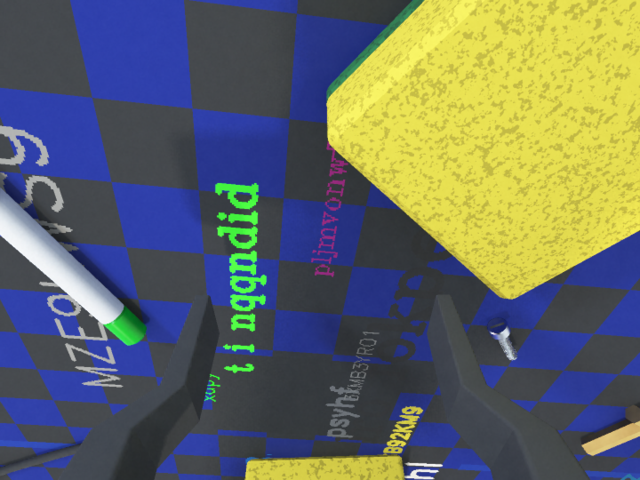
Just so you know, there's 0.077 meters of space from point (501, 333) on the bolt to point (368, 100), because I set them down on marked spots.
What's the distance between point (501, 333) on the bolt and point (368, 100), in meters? 0.077 meters
